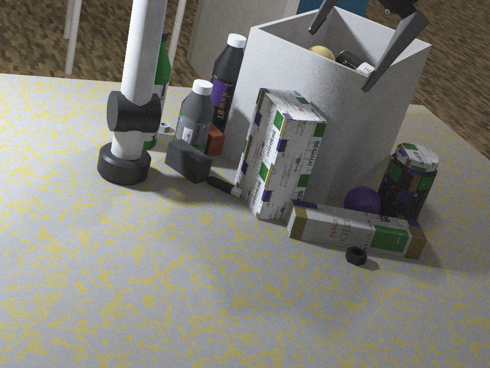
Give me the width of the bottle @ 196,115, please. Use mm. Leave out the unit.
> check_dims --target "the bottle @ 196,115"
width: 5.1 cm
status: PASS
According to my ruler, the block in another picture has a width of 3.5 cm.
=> 51
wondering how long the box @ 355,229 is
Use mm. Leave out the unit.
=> 205
